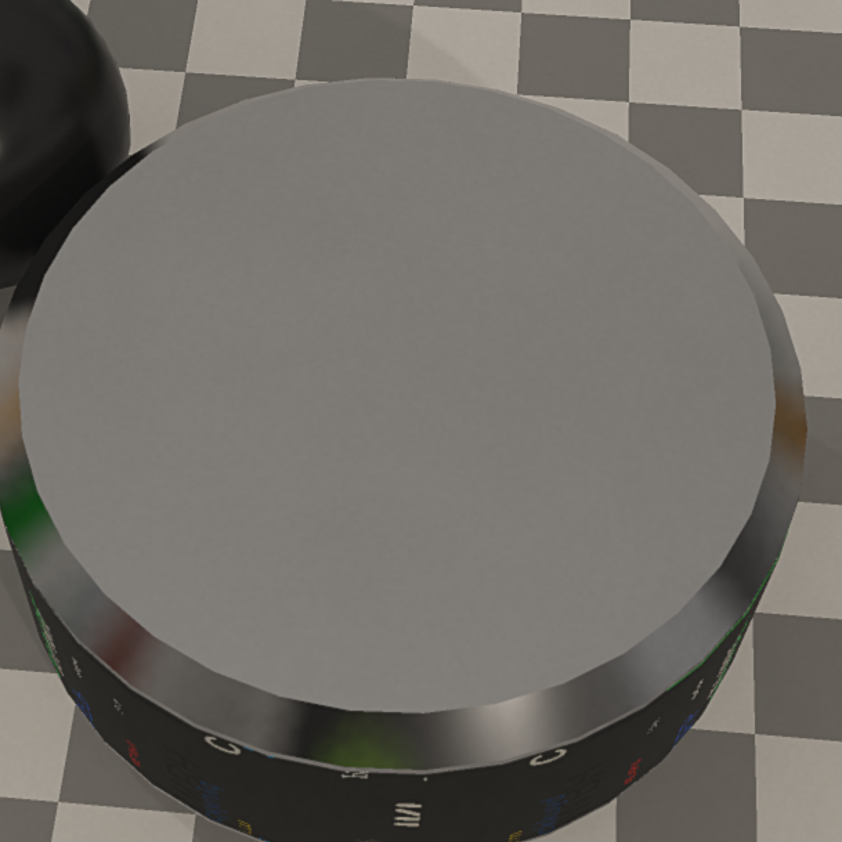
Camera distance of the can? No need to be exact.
18 centimetres.
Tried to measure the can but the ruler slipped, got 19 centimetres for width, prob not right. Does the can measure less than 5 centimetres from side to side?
Nope.
